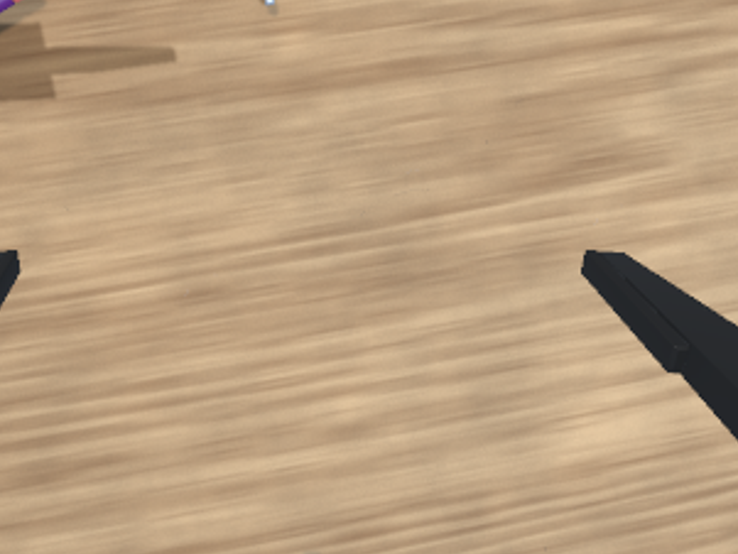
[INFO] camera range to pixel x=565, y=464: 34.7 cm.
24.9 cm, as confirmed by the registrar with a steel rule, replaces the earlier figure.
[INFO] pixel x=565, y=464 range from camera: 24.9 cm.
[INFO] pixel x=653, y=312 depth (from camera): 8.6 cm.
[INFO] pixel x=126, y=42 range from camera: 18.7 cm.
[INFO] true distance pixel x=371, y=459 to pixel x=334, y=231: 7.1 cm.
